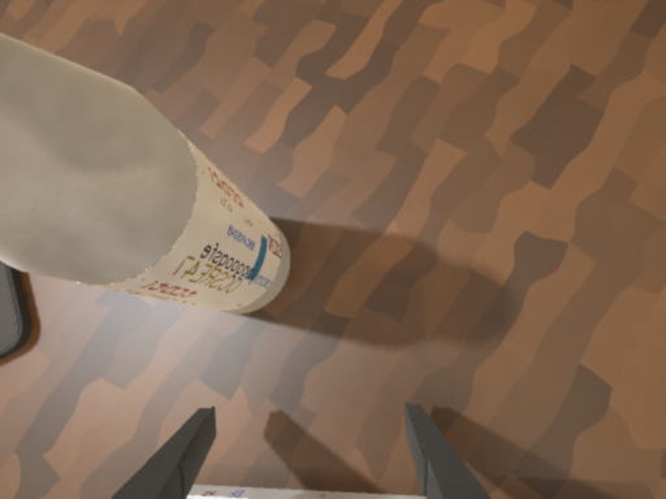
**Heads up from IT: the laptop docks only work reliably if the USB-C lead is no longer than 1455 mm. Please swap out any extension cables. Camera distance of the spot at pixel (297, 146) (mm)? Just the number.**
193

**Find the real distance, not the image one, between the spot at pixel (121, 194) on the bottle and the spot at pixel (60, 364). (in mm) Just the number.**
152

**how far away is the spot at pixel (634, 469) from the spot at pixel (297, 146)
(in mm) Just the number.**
183

